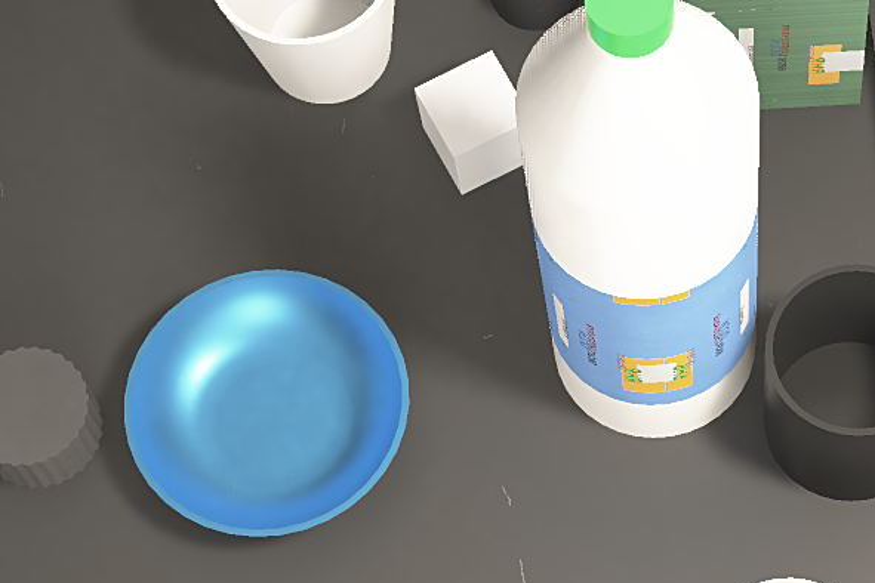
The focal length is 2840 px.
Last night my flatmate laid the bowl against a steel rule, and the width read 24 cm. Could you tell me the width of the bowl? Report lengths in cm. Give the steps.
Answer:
Actual span = 24.0 cm (from the question)
There's nothing to calculate: the width is 24.0 cm.
